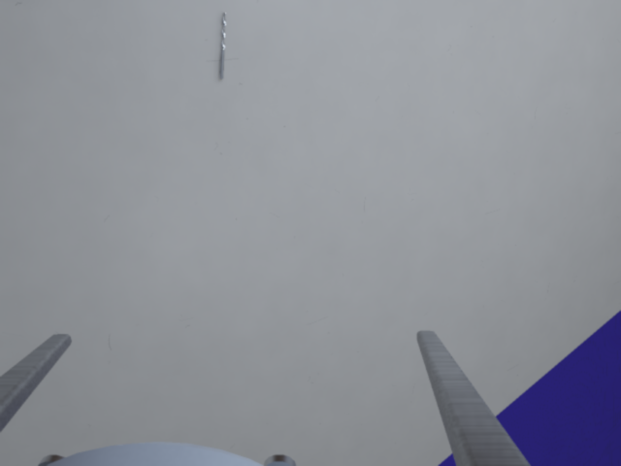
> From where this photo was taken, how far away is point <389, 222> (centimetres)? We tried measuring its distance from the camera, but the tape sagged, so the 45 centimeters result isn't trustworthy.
53.7
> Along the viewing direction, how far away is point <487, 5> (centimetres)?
52.4
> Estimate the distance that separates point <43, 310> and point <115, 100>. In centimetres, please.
18.5
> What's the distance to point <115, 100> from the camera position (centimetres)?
36.3
